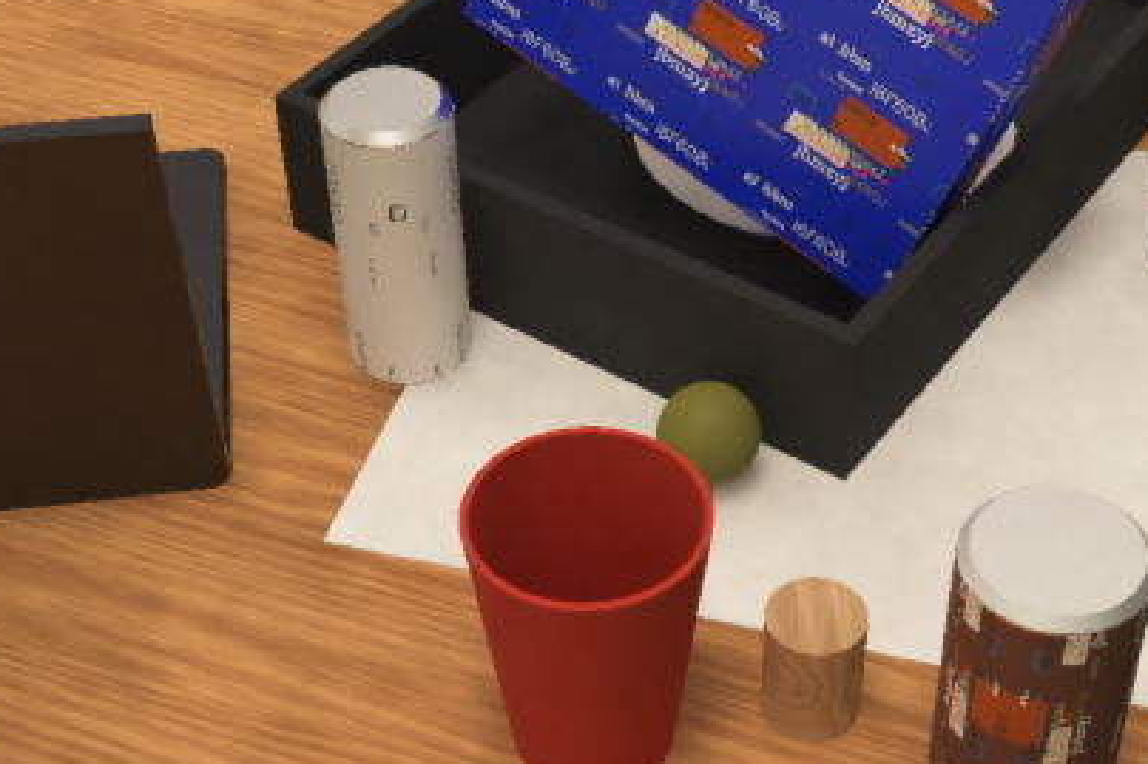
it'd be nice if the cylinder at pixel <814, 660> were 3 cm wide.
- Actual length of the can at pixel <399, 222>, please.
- Roughly 13.6 cm at its longest.
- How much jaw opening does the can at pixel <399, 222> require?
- Looks like 5 cm.
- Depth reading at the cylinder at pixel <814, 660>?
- 77.8 cm, roughly.
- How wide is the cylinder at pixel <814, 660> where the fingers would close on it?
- Around 3.6 cm, I'd say.
